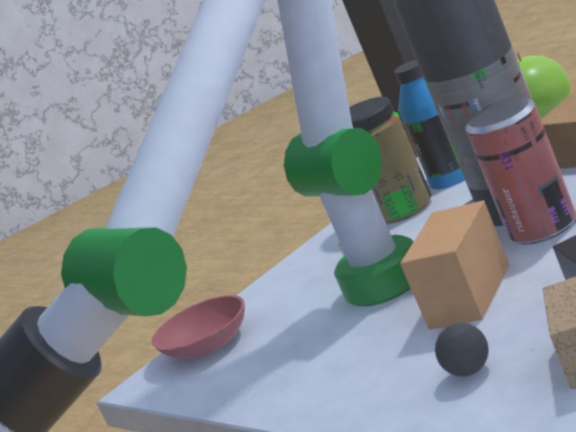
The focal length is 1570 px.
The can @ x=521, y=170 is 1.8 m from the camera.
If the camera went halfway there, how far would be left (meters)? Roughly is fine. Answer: 0.9 m
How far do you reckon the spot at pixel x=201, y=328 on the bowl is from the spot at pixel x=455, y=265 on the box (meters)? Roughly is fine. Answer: 0.4 m
